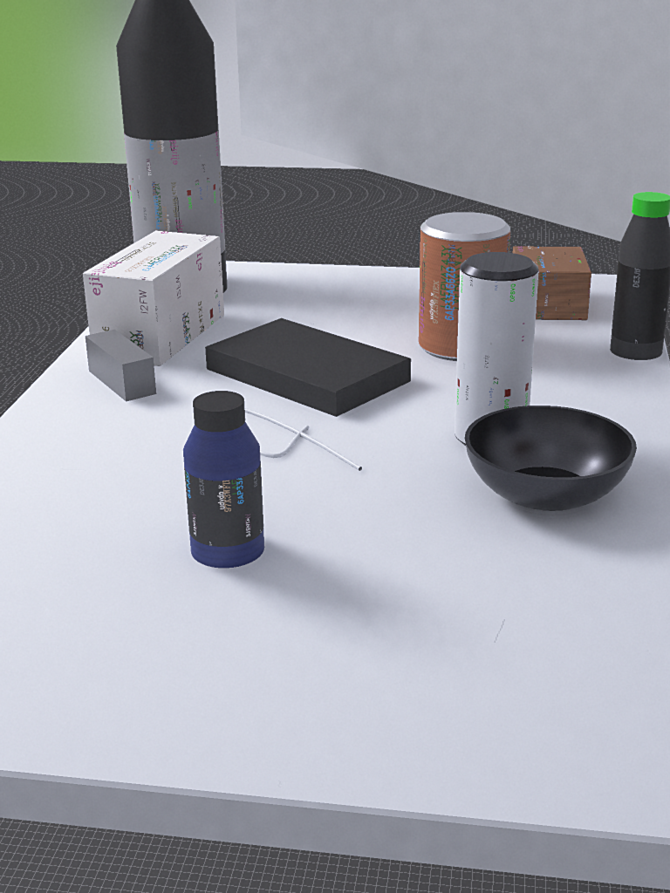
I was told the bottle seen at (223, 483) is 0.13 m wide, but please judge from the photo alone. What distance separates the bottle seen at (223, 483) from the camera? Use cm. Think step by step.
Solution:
Real size ~ 4.5 cm
Edges: (185, 481), (260, 476)
Apparent size = sqrt((260 - 185)**2 + (481 - 476)**2) = 75 px
Focal length ~ 1190 px
Distance from the camera = focal length * real size / apparent size = 1190 * 4.5 / 75 = 71.4 cm
